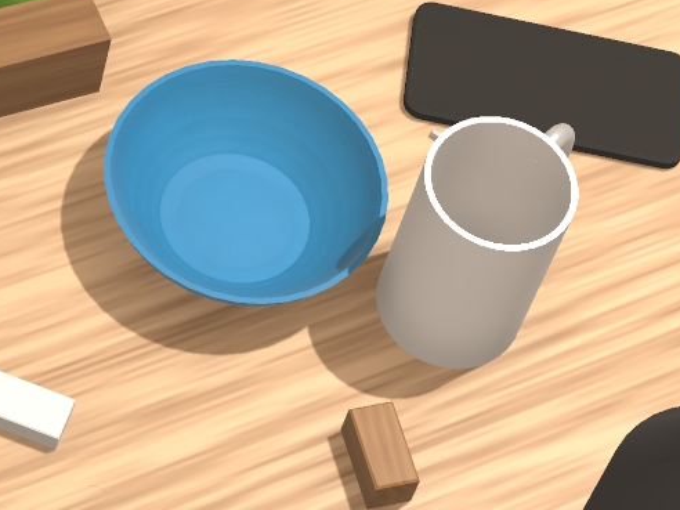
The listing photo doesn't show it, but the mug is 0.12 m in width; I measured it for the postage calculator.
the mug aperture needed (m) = 0.12
